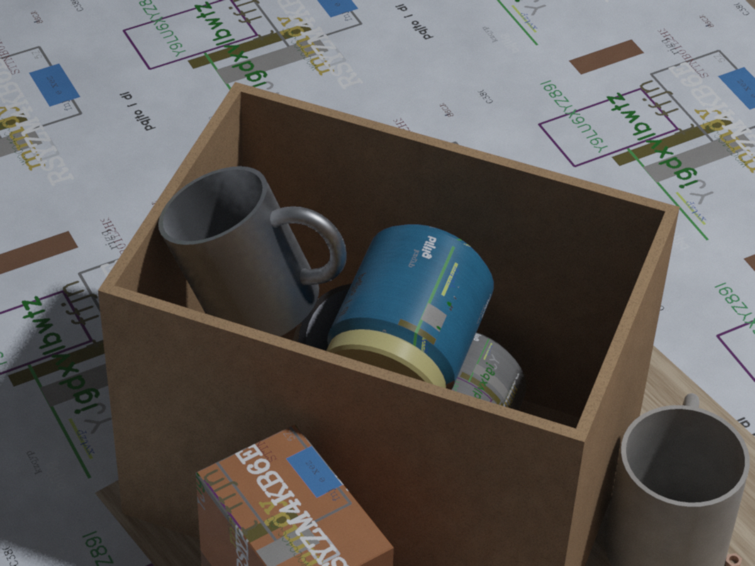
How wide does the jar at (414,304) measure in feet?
0.3 feet

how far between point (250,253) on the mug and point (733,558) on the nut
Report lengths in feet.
1.3 feet

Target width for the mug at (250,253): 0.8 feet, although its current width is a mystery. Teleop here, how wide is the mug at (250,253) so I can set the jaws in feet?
0.4 feet

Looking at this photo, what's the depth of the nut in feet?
4.4 feet

